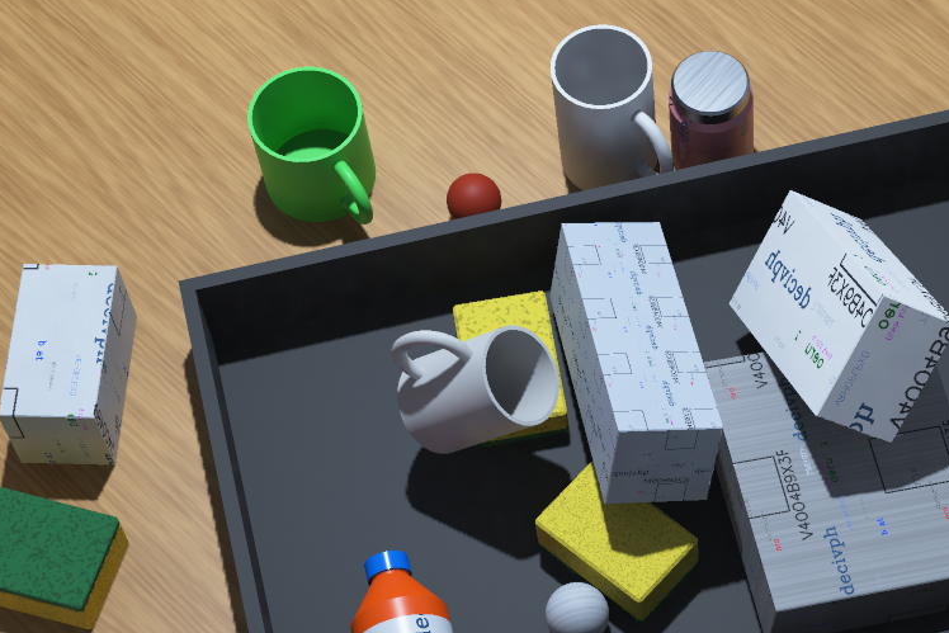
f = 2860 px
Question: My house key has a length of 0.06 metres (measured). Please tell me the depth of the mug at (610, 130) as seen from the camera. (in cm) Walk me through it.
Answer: True size ~ 11.3 cm
Endpoints: (588, 27), (621, 181)
Size in the image = sqrt((621 - 588)**2 + (181 - 27)**2) = 157 px
Distance from the camera = focal length * true size / size in the image = 2860 * 11.3 / 157 = 205.8 cm
